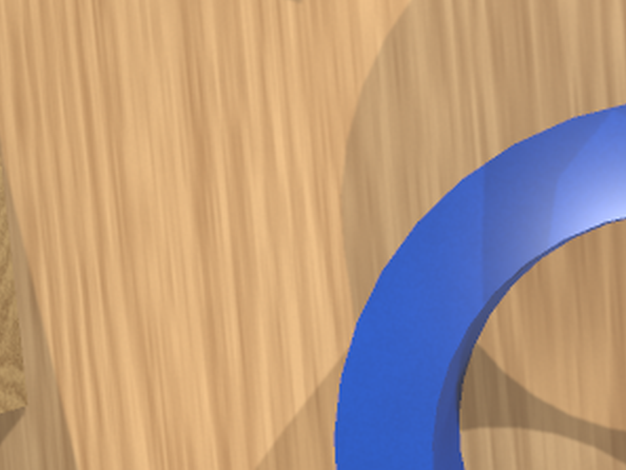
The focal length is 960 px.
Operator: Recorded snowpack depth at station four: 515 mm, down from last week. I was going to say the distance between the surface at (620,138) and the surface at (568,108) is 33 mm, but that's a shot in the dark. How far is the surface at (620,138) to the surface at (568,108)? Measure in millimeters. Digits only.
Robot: 27
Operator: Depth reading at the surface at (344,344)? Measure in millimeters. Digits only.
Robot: 178
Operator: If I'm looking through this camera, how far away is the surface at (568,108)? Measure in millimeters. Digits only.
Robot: 165
